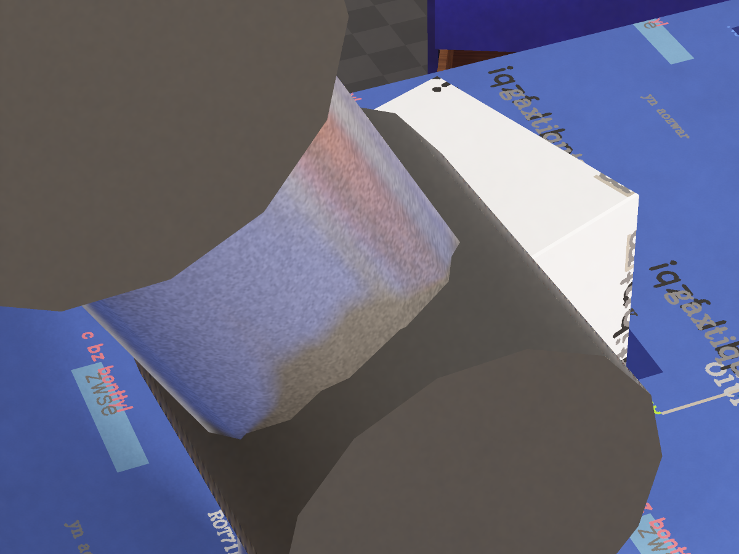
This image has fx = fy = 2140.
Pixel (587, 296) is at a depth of 27 in.
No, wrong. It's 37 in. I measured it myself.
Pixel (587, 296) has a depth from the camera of 37 in.
